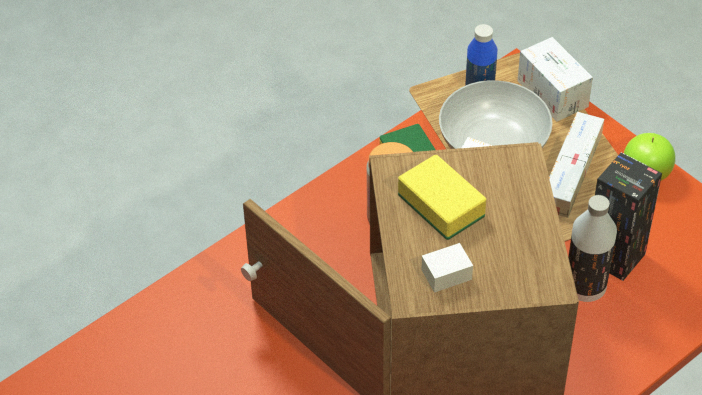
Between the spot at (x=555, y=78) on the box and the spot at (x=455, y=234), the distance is 0.5m.
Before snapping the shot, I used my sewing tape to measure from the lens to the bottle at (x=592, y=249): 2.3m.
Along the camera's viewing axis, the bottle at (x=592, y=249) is 2.3m out.
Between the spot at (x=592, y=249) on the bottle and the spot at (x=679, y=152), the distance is 1.6m.
